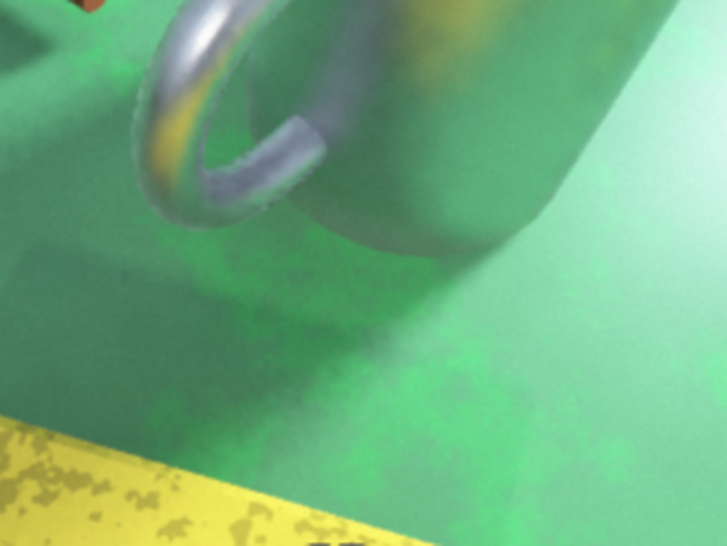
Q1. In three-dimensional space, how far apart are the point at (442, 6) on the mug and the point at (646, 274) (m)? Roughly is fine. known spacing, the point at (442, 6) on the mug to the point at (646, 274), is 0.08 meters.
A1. 0.08 meters

